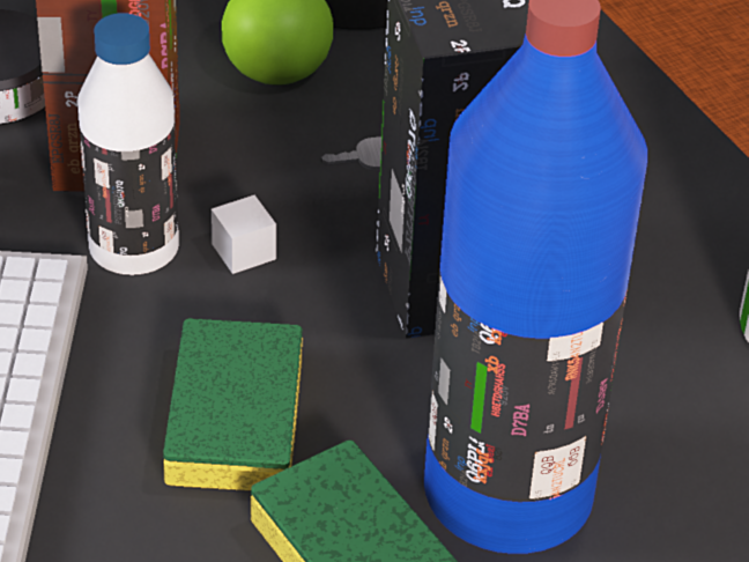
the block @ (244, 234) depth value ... 119 centimetres
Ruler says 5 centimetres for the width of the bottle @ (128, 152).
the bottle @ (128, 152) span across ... 5 centimetres
